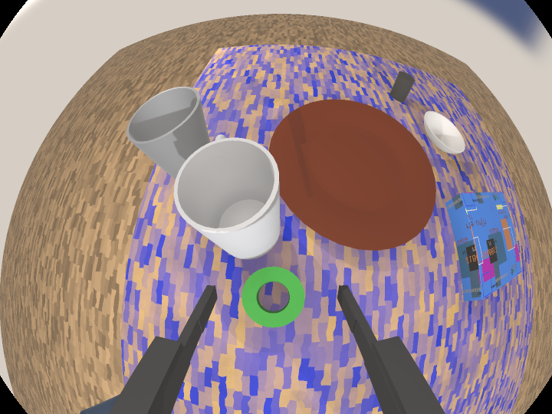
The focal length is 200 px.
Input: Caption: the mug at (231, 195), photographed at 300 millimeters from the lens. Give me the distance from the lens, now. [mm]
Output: 300
